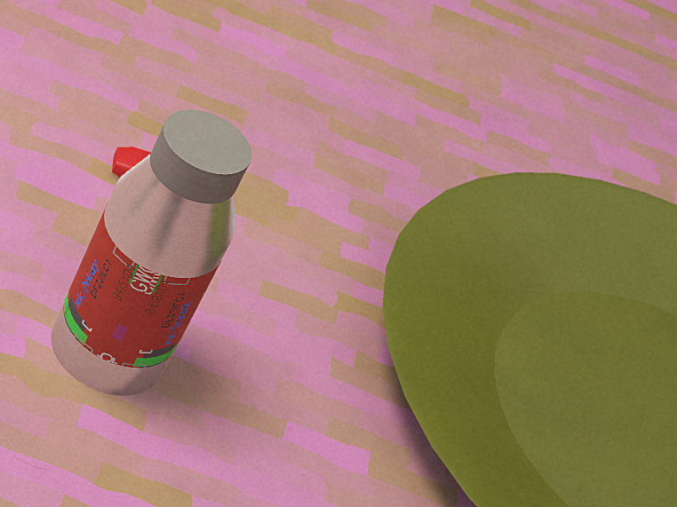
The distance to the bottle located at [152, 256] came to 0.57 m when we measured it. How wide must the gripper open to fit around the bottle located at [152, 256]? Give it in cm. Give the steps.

Distance from the camera = 57.0 cm (given)
Edges: (98, 224), (211, 280)
Span in the image = √((211 - 98)² + (280 - 224)²) = 126 px
Focal length ≈ 1730 px
Physical span = distance from the camera · span in the image / focal length = 57.0 · 126 / 1730 = 4.2 cm
